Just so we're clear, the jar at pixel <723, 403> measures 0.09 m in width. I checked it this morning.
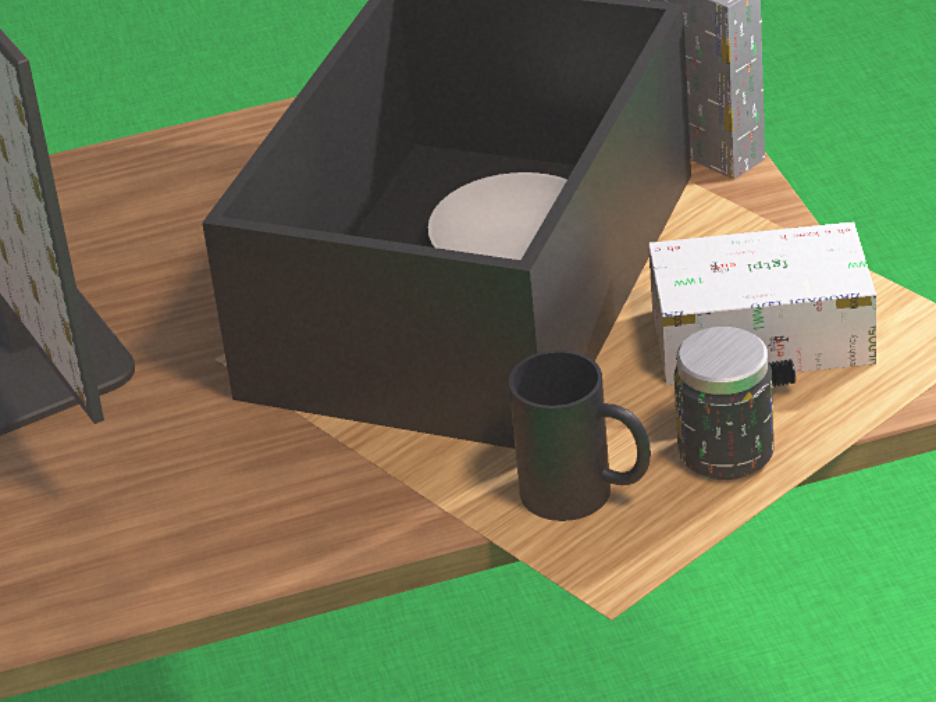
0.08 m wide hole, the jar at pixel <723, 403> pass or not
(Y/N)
N
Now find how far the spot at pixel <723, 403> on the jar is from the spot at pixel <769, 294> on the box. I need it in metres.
0.19 m
